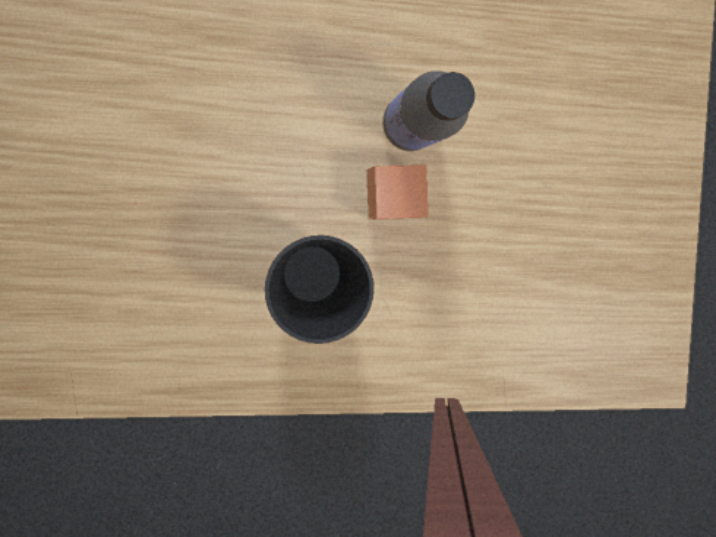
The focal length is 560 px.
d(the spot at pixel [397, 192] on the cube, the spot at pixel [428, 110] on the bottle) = 8.3 cm
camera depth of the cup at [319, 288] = 48.4 cm
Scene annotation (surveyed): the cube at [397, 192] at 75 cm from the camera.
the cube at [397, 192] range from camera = 75 cm
